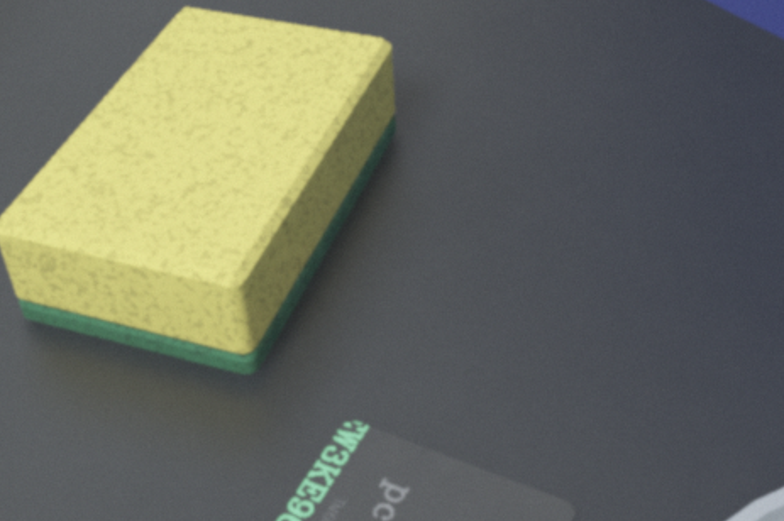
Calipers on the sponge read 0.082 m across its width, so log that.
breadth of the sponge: 0.082 m.
